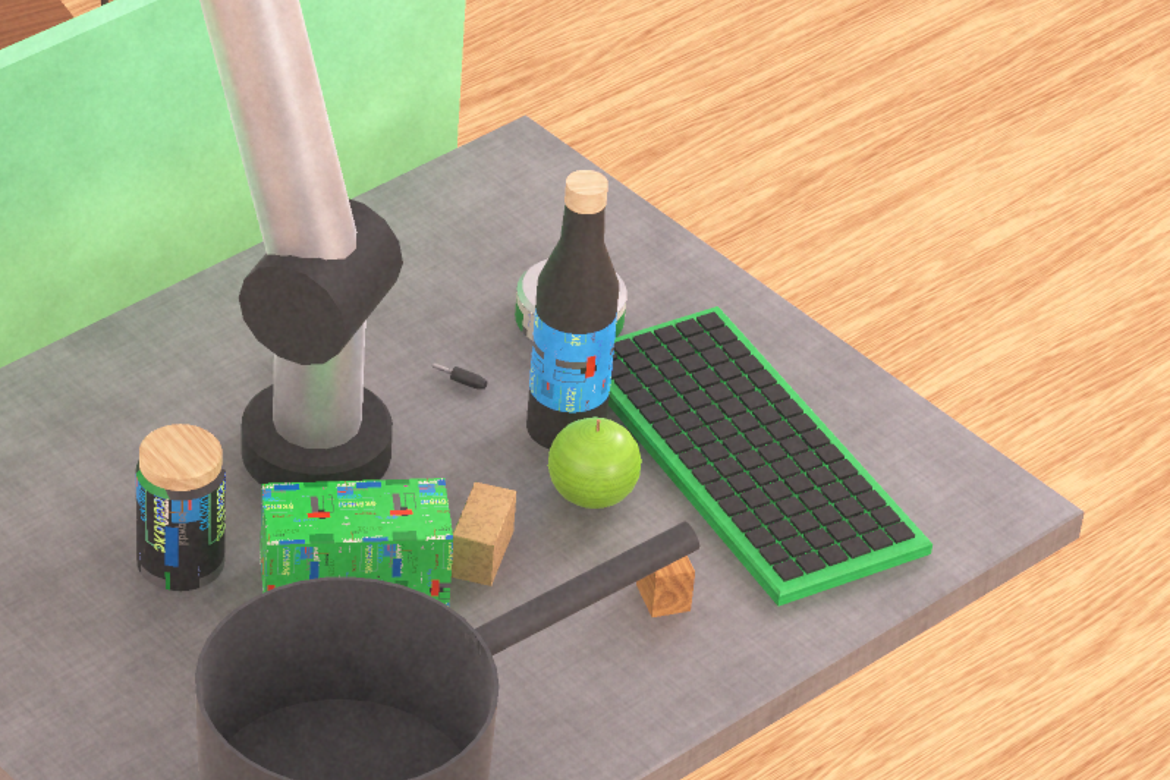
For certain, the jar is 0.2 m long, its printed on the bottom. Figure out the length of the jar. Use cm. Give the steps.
Real size = 20.0 cm (given)
No estimate is needed, so the answer is 20.0 cm.
